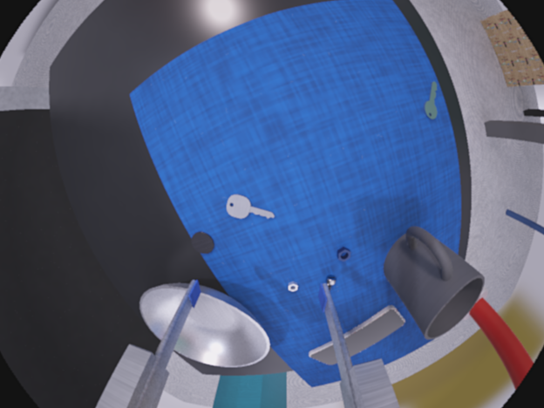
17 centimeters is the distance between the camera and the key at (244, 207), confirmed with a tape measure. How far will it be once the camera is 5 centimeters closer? 12 centimeters
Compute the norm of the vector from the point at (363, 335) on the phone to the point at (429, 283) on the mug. 16.7 centimeters
